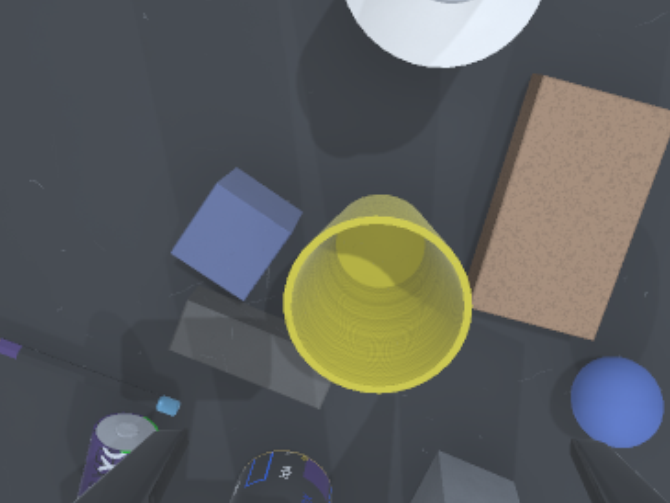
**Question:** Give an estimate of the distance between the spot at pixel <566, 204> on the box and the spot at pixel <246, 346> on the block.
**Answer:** 167 millimetres

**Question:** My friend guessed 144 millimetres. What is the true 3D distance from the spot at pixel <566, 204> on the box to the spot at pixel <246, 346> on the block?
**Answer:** 167 millimetres

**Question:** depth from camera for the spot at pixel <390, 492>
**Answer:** 374 millimetres

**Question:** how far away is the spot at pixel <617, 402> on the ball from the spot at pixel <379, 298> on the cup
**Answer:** 121 millimetres

